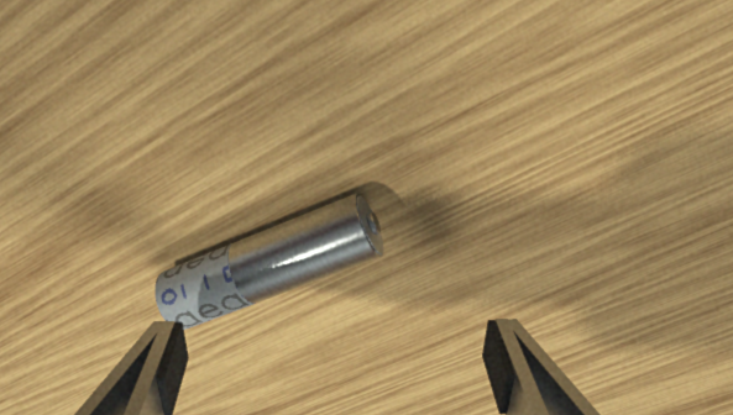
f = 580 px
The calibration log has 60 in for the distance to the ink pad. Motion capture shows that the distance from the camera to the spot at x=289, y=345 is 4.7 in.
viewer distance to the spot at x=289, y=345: 4.7 in.
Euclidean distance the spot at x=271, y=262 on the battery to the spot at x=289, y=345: 1.3 in.
